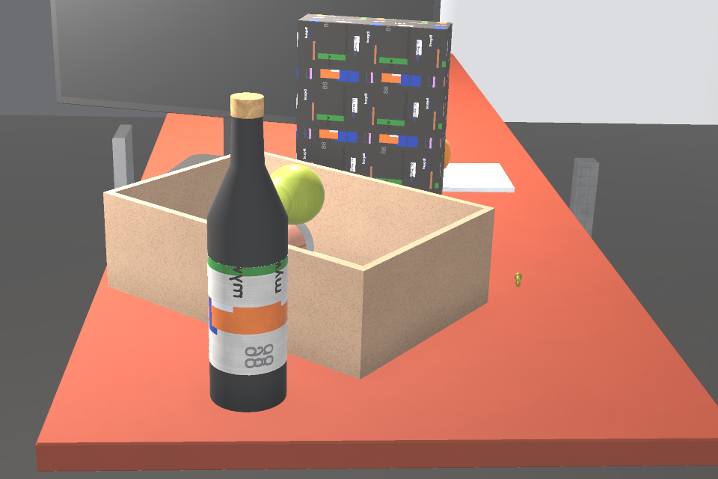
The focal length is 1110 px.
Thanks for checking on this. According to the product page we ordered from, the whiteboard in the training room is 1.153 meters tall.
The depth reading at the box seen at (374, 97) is 1.421 meters.
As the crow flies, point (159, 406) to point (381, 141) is 0.514 meters.
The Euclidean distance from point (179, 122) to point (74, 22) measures 0.387 meters.
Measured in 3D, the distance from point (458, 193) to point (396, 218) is 0.382 meters.
